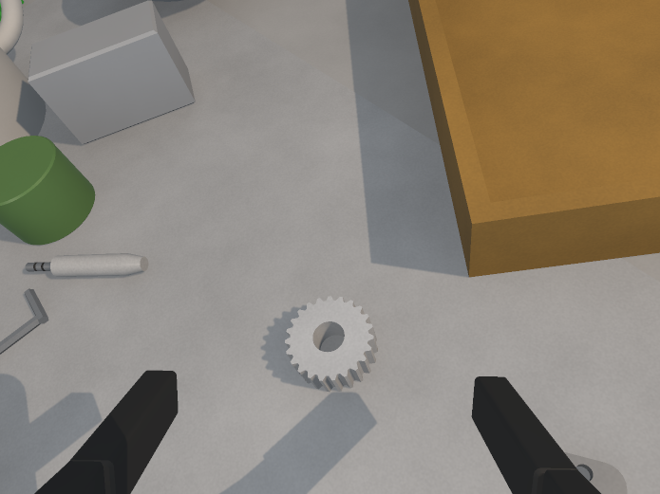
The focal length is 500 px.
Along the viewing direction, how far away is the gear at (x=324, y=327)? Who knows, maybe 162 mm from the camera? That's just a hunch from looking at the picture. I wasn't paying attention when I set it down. The gear at (x=324, y=327) sits 149 mm from the camera.
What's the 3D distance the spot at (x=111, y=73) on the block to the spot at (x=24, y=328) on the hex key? Measured point to point, the spot at (x=111, y=73) on the block and the spot at (x=24, y=328) on the hex key are 109 mm apart.
